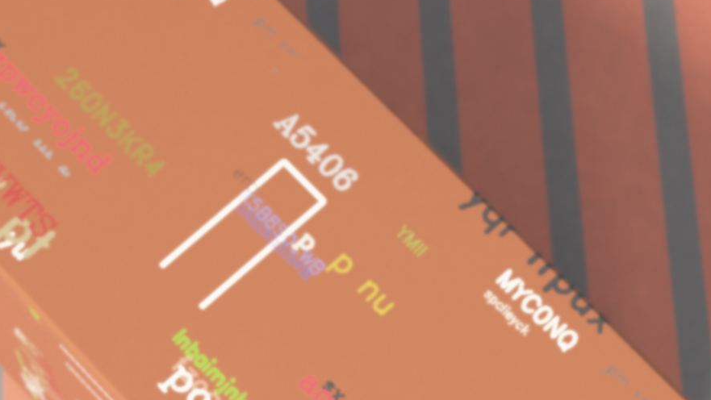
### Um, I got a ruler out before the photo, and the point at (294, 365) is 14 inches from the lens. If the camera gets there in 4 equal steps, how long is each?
3.5 inches

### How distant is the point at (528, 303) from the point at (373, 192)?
about 1 inch

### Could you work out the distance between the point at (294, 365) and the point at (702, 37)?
about 5.1 inches

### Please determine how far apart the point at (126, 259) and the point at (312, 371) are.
about 1.2 inches

